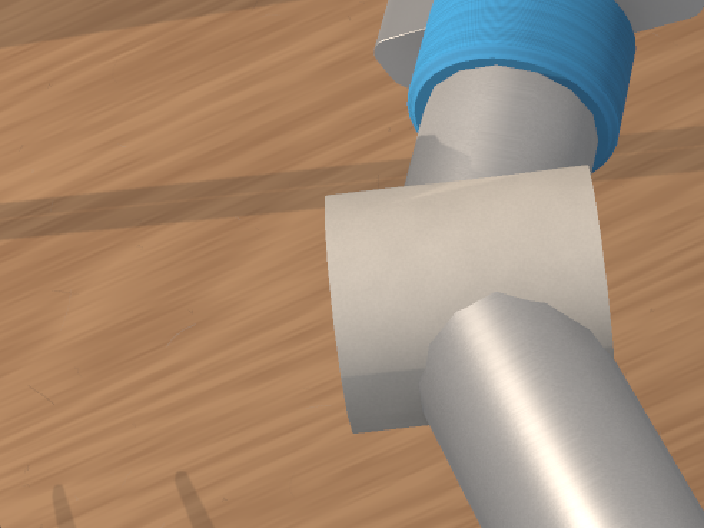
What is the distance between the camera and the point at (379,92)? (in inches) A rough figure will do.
It's 49 in away.
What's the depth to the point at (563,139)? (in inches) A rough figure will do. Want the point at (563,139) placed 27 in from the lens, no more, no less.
29 in or so.
